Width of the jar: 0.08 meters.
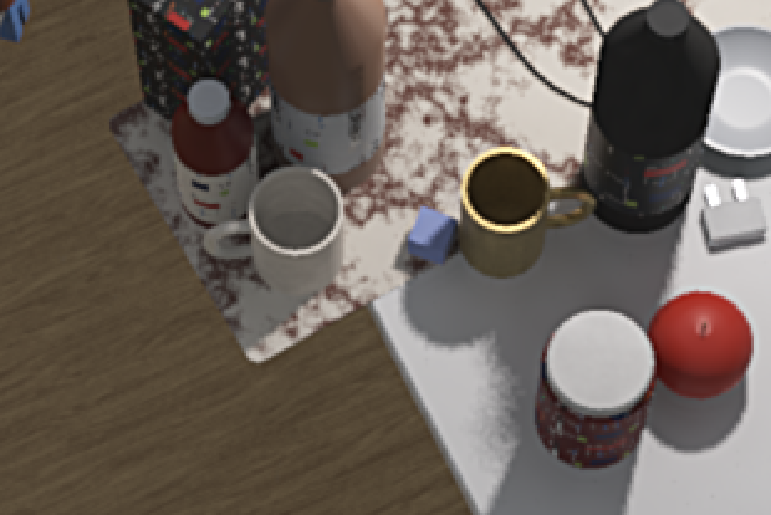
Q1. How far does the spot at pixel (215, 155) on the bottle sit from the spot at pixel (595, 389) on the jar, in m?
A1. 0.33 meters.

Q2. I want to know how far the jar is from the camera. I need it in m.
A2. 2.5 meters.

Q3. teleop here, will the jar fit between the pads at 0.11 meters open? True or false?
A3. True.

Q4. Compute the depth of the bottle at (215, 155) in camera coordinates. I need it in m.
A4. 2.56 meters.

